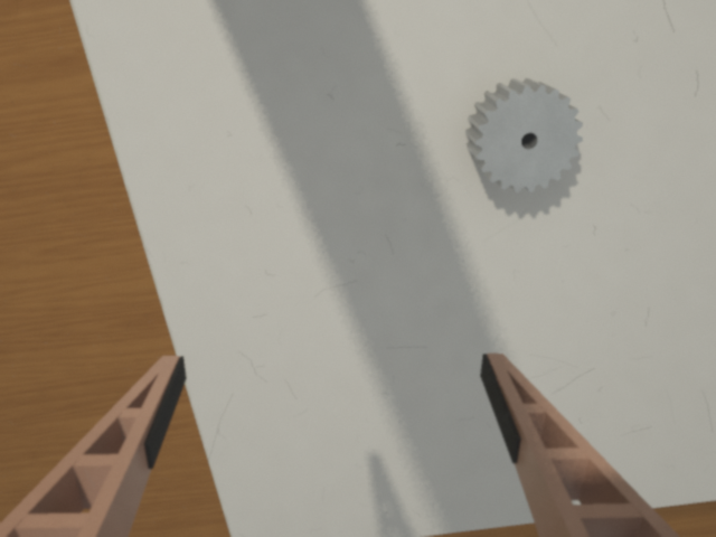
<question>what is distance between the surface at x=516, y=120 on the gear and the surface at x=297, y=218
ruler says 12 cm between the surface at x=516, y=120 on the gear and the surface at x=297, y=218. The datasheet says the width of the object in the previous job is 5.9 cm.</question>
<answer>12 cm</answer>
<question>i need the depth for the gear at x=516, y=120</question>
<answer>approximately 27.6 cm</answer>
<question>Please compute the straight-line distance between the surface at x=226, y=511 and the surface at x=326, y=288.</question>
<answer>approximately 18.1 cm</answer>
